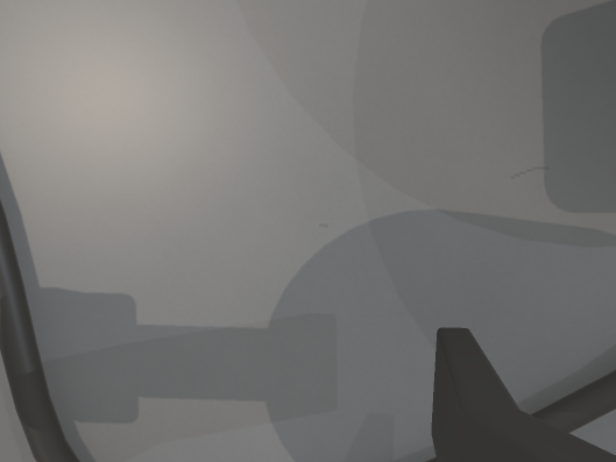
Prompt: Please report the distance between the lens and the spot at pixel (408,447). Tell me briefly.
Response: 122 millimetres.

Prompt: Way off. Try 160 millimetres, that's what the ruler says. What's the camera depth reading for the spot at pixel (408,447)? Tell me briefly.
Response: That's 160 millimetres.

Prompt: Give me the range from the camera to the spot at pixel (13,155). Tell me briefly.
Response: That's 151 millimetres.

